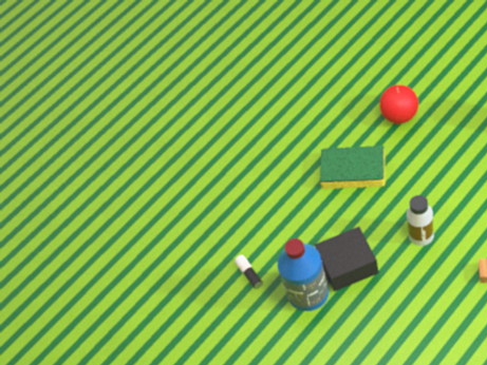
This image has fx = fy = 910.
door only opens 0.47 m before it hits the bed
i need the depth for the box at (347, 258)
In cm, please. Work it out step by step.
Physical span ≈ 8.4 cm
Opposite edges: (323, 268), (370, 249)
Apparent span = √((370 - 323)² + (268 - 249)²) = 51 px
Depth = focal length × physical span / apparent span = 910 × 8.4 / 51 = 149.9 cm
